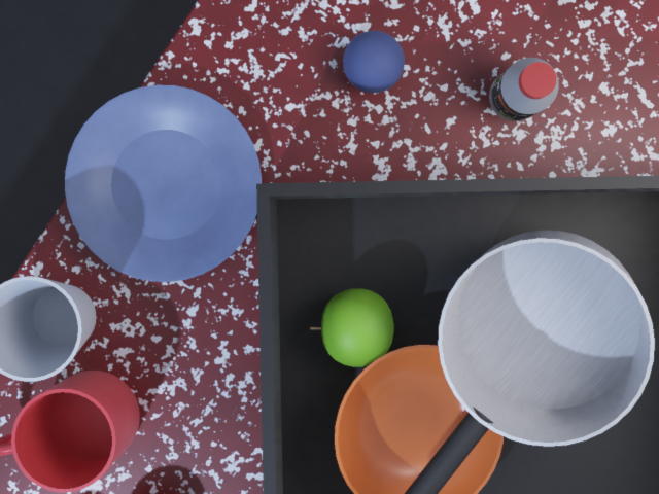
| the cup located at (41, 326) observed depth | 95.7 cm |
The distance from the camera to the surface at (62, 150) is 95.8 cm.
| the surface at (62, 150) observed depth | 95.8 cm |
